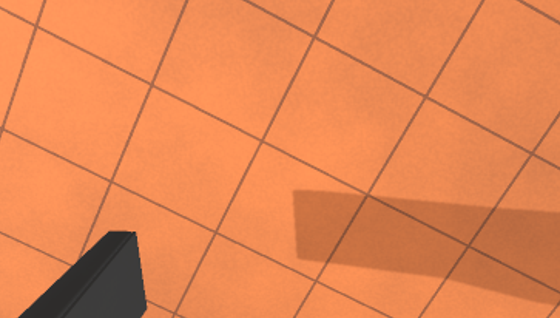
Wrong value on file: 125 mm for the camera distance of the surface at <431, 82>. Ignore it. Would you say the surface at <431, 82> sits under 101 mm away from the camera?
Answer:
No
